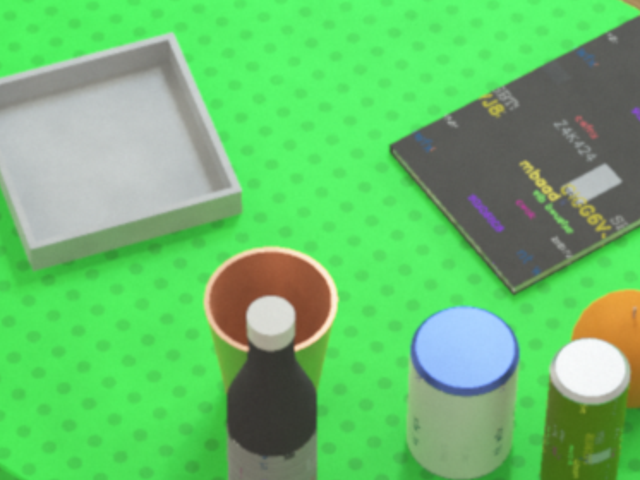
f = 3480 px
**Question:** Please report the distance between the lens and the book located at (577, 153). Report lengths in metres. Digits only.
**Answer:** 2.57

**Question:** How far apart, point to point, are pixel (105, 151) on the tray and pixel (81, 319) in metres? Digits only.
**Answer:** 0.15

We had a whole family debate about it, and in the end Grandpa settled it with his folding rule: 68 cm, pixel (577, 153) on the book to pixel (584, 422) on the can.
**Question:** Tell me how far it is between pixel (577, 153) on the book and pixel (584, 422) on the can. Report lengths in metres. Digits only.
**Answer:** 0.68

